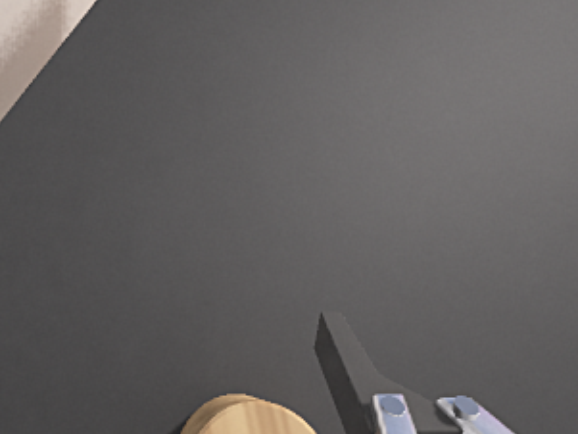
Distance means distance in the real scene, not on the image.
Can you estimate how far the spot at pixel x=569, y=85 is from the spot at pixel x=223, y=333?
It's about 244 mm.

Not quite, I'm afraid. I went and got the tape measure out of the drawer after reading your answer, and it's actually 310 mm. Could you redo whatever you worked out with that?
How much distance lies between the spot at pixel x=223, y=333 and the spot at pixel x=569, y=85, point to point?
No need to estimate: it's 310 mm.

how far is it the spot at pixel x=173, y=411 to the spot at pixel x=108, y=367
It comes to 40 mm.

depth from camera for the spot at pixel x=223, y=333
It's 263 mm away.

